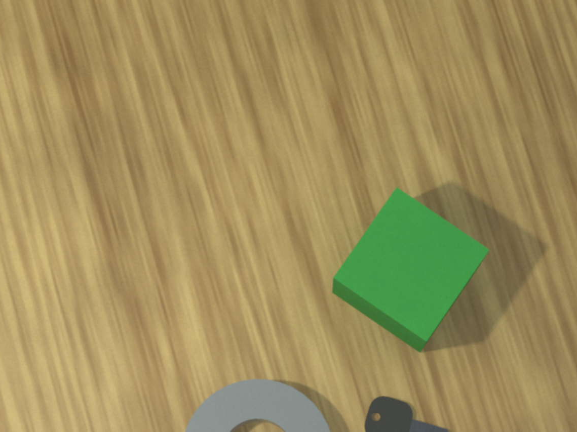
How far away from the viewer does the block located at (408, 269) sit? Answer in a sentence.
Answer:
The camera is 759 mm from the block located at (408, 269).
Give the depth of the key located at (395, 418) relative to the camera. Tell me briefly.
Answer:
793 mm or so.
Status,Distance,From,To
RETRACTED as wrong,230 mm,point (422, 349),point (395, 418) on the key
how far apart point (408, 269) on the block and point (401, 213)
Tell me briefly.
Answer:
About 24 mm.
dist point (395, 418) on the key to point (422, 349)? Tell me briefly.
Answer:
Roughly 33 mm.
